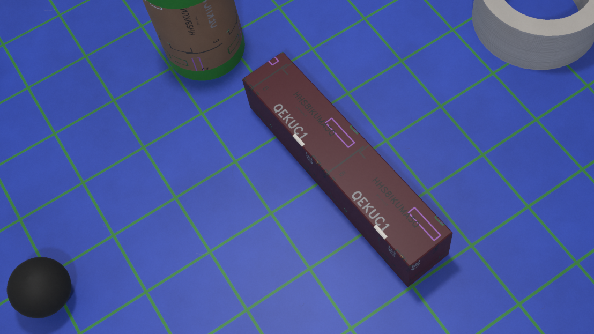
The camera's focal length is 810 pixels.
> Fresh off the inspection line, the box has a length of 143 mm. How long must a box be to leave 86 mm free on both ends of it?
That comes to 315 mm.
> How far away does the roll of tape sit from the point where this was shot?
445 mm.
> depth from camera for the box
Depth: 414 mm.
